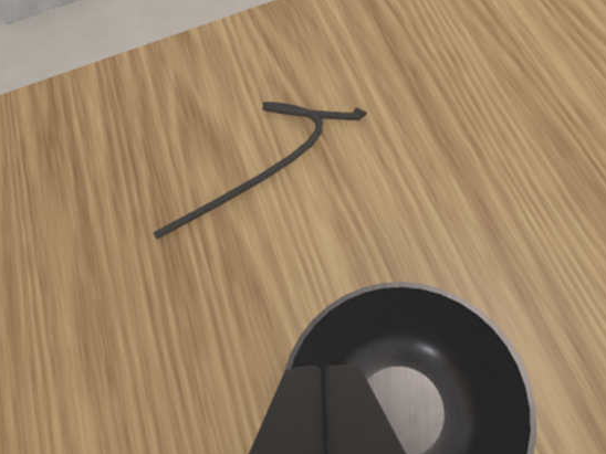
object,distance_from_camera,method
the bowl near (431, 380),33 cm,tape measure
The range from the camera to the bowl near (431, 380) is 33 cm.
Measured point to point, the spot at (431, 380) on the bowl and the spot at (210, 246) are 18.2 cm apart.
